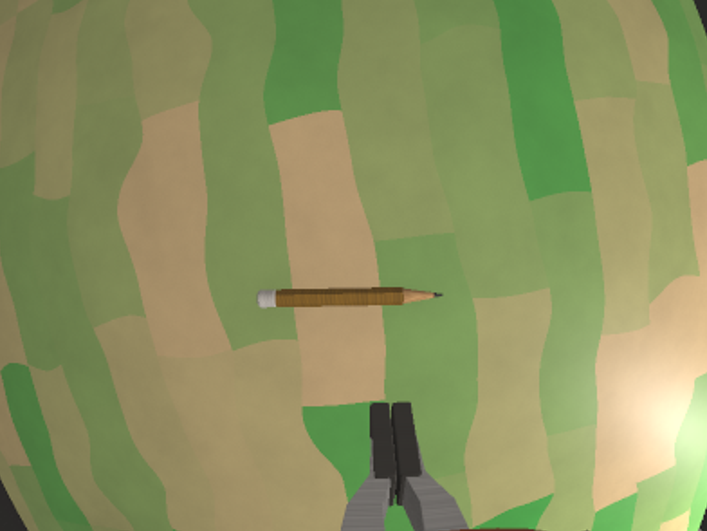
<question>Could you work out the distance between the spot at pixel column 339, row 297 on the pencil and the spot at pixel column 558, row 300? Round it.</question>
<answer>14 cm.</answer>
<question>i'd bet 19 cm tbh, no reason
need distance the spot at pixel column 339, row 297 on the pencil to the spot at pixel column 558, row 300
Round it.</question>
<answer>14 cm.</answer>
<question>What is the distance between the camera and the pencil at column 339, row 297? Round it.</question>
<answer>23 cm.</answer>
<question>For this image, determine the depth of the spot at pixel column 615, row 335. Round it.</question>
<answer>23 cm.</answer>
